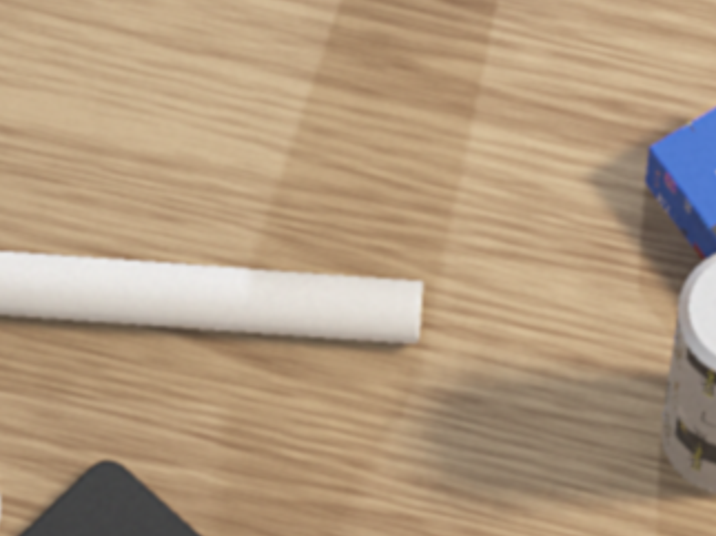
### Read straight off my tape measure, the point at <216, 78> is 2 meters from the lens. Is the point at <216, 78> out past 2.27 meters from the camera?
no

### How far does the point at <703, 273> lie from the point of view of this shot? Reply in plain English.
Depth: 1.81 meters.

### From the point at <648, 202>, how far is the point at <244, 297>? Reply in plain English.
Straight line: 0.19 meters.

